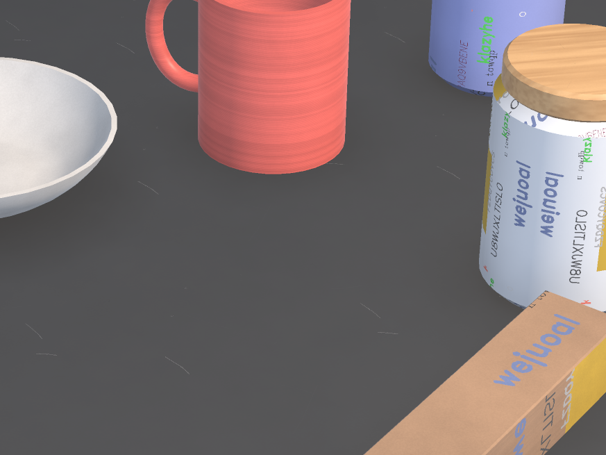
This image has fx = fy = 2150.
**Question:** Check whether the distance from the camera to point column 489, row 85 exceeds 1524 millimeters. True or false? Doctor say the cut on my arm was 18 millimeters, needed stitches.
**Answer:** False.

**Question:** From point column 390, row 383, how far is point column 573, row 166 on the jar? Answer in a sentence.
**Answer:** In the real scene, point column 573, row 166 on the jar and point column 390, row 383 are separated by 133 millimeters, point to point.

